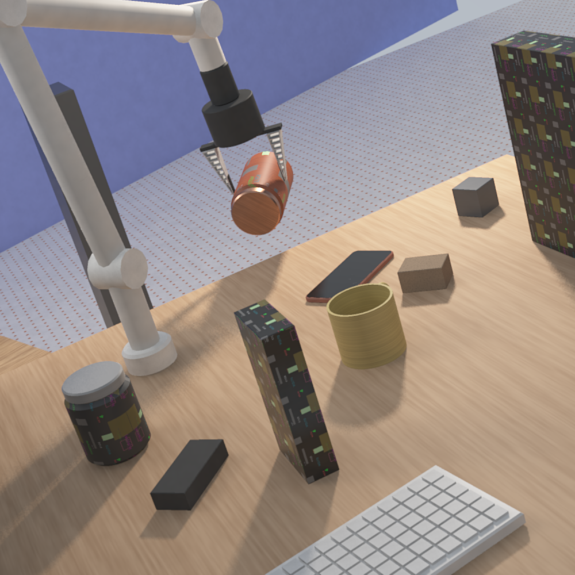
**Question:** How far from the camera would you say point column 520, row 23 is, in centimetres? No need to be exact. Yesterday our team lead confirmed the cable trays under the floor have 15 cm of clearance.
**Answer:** 631 cm

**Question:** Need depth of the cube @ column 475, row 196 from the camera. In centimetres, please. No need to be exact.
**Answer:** 171 cm

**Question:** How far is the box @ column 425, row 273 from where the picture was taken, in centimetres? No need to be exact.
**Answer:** 154 cm

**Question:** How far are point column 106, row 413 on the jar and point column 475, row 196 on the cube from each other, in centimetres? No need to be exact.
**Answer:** 69 cm

